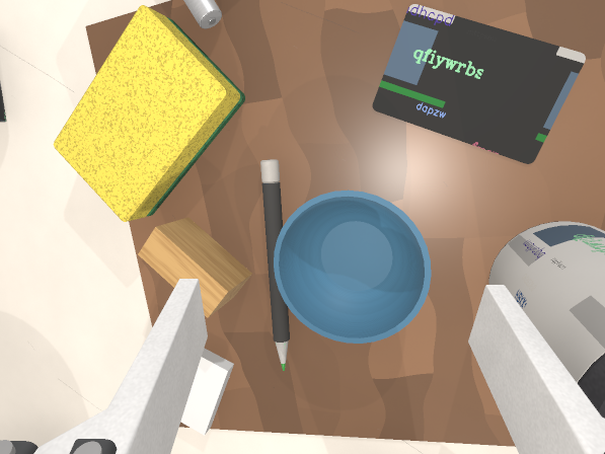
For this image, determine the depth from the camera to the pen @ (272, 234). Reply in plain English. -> Approximately 22.8 cm.
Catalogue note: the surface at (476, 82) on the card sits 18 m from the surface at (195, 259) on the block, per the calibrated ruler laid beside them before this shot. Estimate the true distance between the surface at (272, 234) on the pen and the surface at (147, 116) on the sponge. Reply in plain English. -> Somewhere around 9.5 cm.
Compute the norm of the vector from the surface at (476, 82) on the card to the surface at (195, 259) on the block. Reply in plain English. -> About 17.5 cm, going by the photo. Is 18 m a typo?
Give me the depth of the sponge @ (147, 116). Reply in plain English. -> Looks like 21.8 cm.
